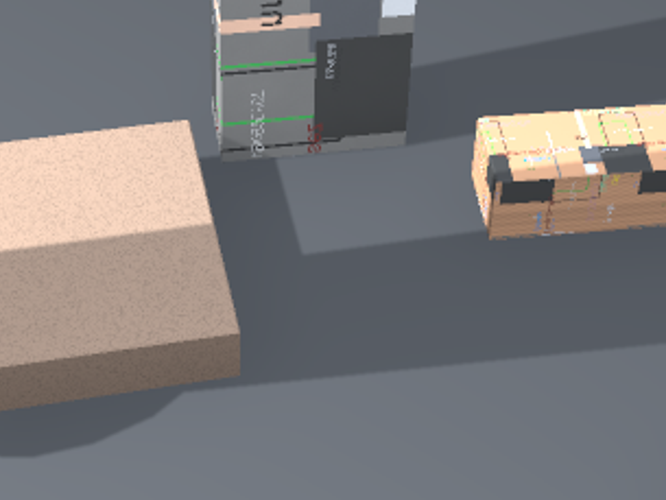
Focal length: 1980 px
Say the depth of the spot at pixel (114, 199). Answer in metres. The camera depth at the spot at pixel (114, 199) is 0.848 m.
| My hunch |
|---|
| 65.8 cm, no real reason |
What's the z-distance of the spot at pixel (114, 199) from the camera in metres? The camera depth at the spot at pixel (114, 199) is 0.848 m.
